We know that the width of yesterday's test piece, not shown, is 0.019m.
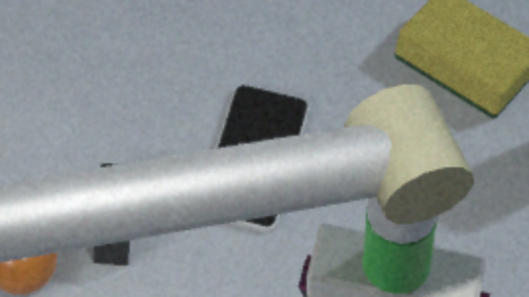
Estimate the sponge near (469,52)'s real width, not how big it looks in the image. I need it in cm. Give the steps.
Depth ≈ 158.2 cm
Endpoints: (444, 89), (491, 13)
Size in the image = √((491 - 444)² + (89 - 13)²) = 89 px
Focal length ≈ 1750 px
True size = depth × size in the image / focal length = 158.2 × 89 / 1750 = 8.0 cm
